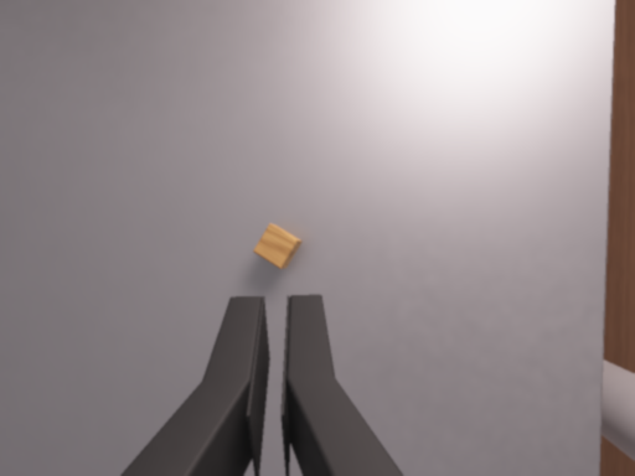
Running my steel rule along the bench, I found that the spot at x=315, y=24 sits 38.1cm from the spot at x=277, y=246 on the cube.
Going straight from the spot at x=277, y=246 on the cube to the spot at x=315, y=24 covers 38.1cm.
